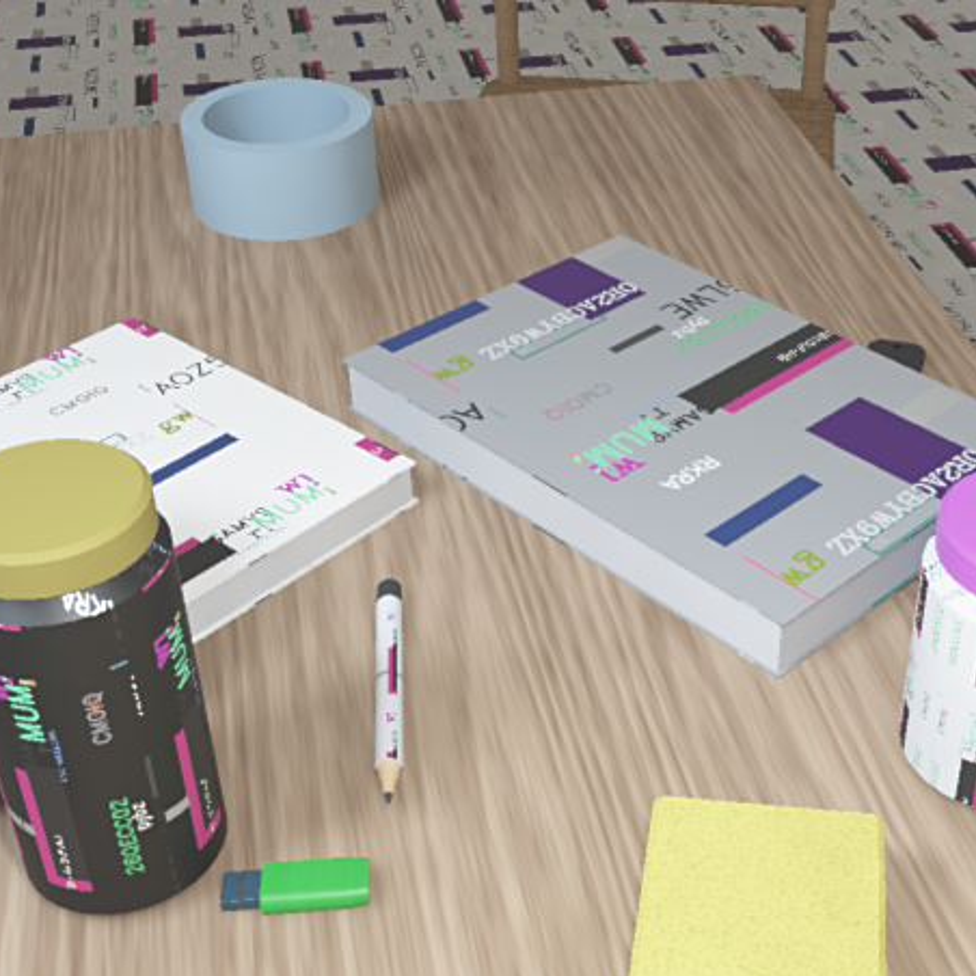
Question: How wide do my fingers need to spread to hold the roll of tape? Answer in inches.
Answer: My estimate is 3.7 in.

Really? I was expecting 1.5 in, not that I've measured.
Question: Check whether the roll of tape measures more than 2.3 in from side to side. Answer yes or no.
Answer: yes

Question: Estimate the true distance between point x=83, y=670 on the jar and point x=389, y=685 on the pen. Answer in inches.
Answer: I get 5.7 in.

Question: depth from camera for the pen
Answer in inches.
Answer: Maybe 22.3 in.

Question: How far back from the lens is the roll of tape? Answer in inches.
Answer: It's 32.6 in away.

